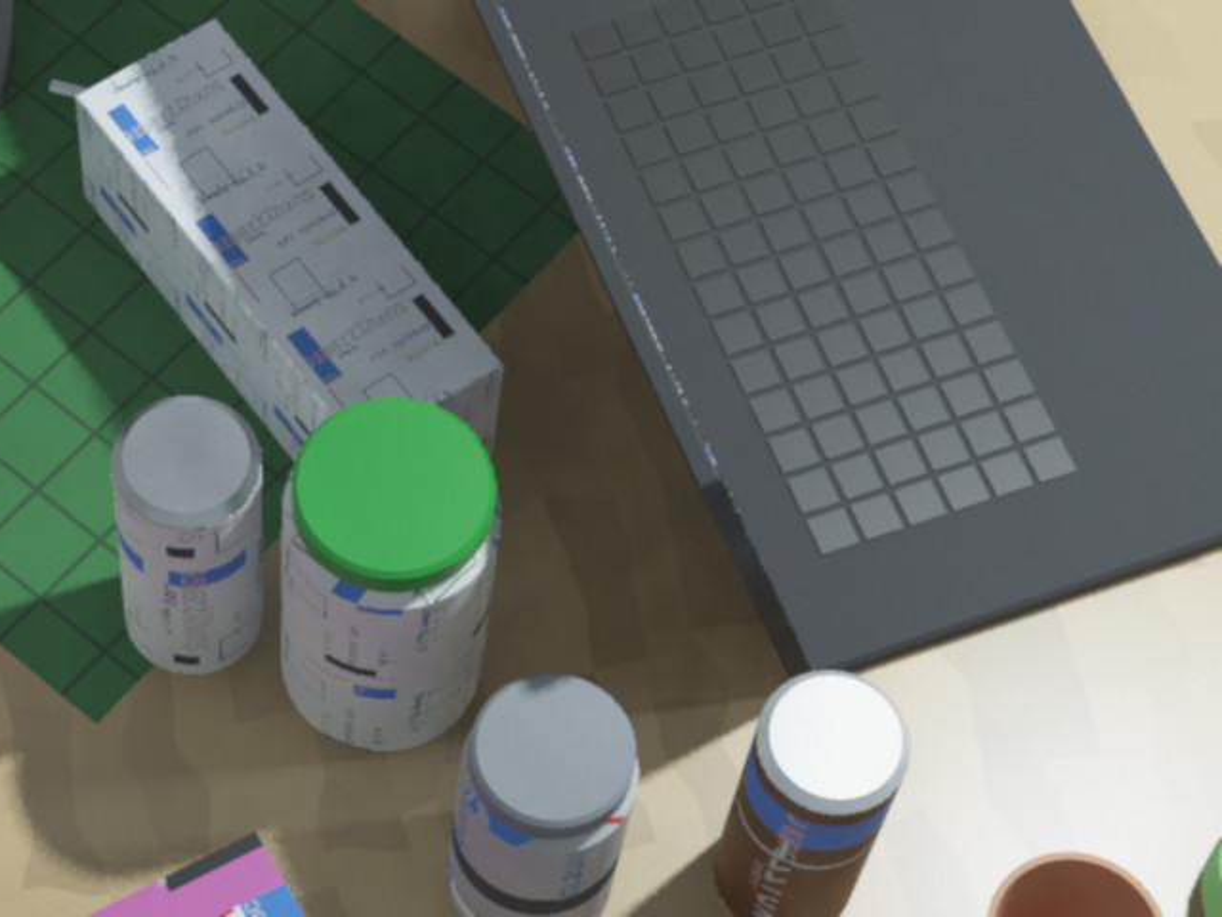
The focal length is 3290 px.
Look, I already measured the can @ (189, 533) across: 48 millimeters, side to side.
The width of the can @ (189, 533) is 48 millimeters.
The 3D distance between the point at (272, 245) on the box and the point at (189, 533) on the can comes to 152 millimeters.
